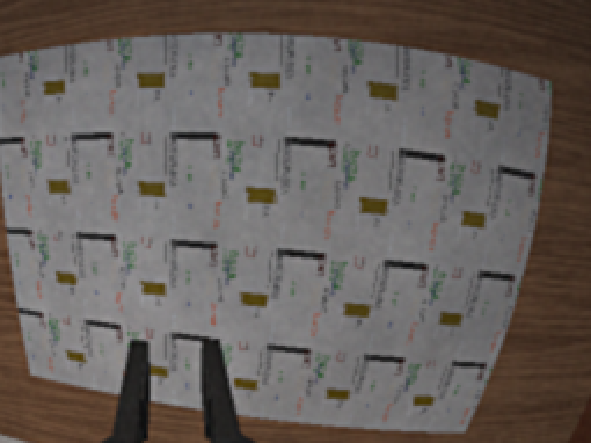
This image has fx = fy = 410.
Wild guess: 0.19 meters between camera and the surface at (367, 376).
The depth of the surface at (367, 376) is 0.22 meters.
